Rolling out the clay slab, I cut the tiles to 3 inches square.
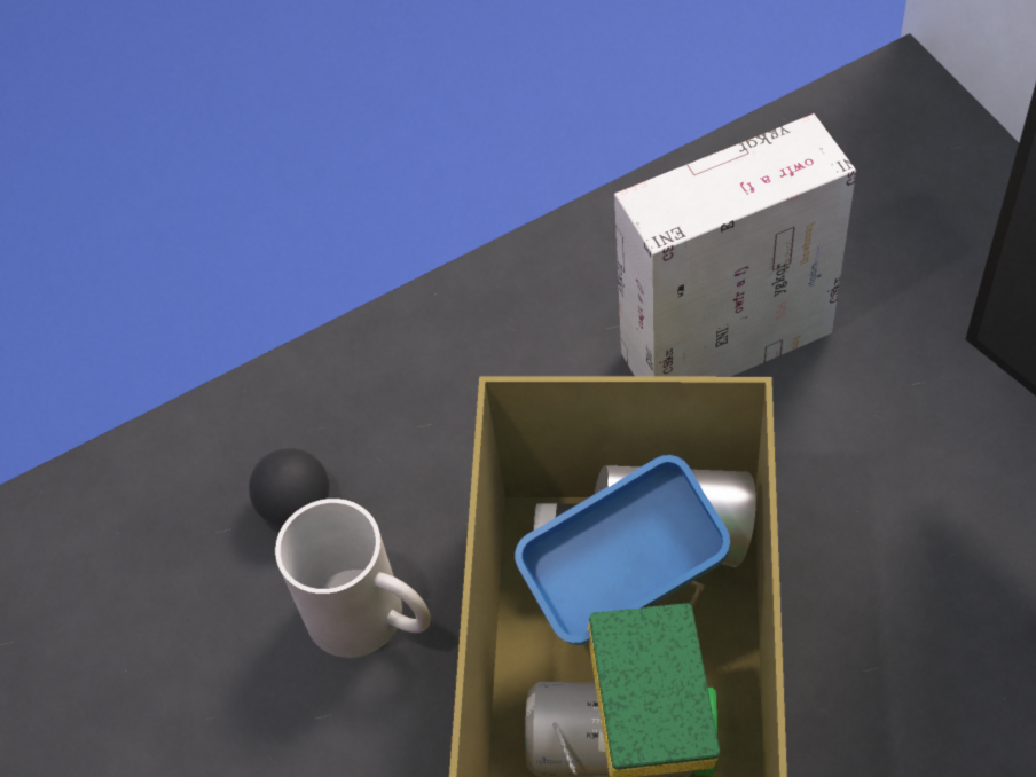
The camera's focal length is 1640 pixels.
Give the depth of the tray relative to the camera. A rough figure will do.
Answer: 44 inches
